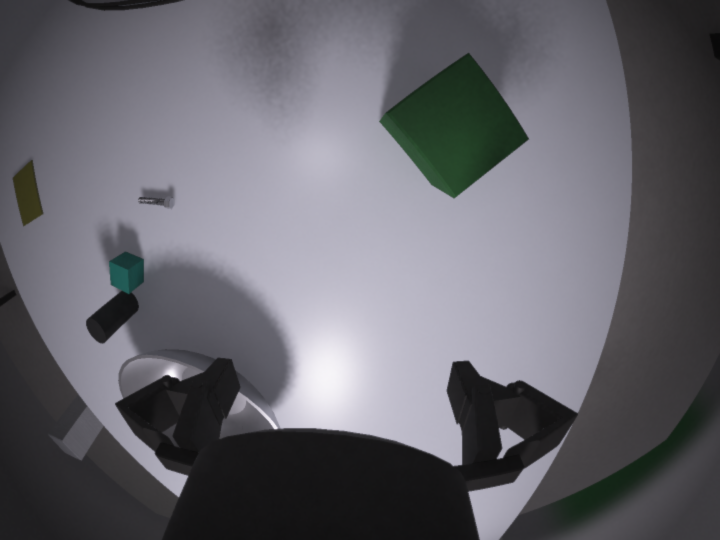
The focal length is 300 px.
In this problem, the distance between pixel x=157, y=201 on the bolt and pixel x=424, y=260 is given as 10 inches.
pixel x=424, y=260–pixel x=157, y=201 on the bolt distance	10 inches
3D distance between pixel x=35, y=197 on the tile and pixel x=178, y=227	11 inches
